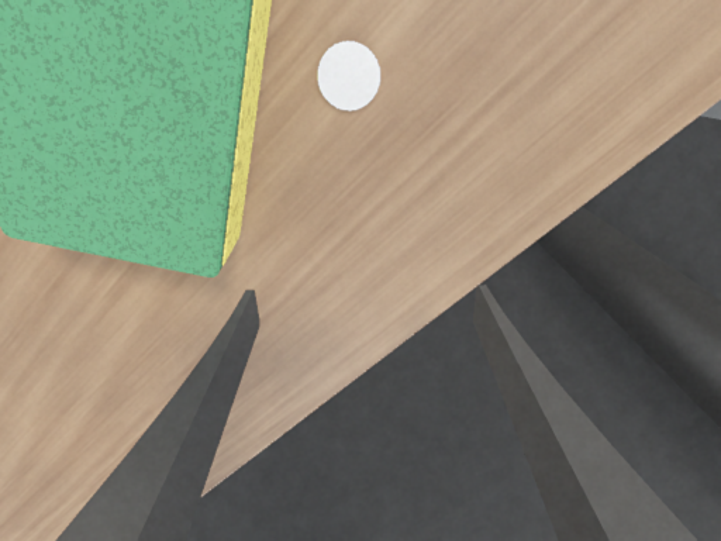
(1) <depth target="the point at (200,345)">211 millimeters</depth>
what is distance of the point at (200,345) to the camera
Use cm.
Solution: 21.1 centimeters.
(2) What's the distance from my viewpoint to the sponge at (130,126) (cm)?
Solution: 12.6 centimeters.
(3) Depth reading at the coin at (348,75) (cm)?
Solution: 15.3 centimeters.
